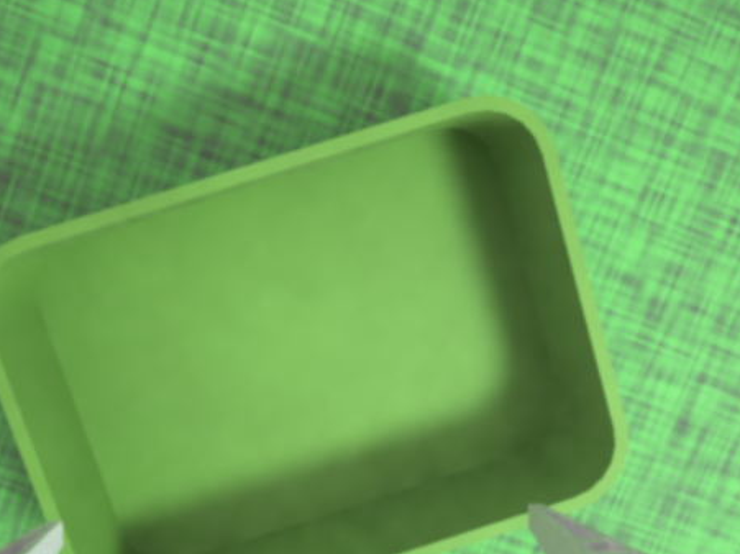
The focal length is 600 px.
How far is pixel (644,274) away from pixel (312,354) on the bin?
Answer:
176 mm.
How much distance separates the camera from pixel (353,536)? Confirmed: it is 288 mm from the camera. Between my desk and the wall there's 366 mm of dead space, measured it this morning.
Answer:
288 mm.
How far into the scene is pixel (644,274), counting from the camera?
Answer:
328 mm.
